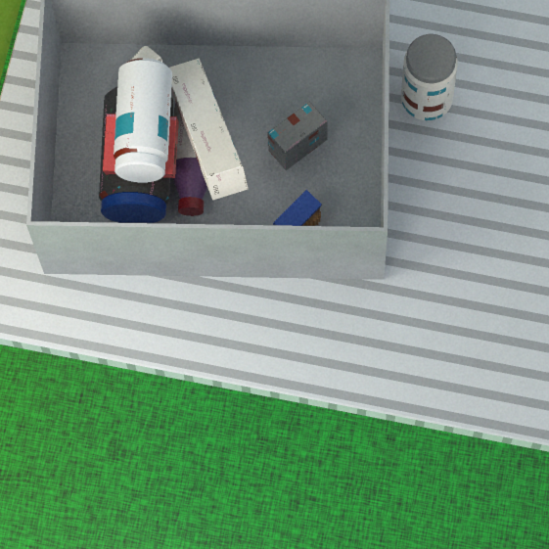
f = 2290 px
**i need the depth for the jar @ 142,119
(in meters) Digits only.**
2.59

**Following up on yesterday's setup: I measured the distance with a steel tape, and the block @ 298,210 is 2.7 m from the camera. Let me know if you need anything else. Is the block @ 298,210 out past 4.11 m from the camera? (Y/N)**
N

